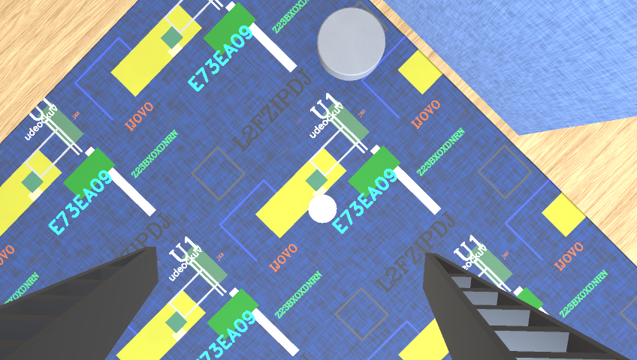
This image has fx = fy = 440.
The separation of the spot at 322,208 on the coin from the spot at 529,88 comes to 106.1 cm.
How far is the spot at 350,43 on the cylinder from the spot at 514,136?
135.9 cm
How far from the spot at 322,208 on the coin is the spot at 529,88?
106.1 cm
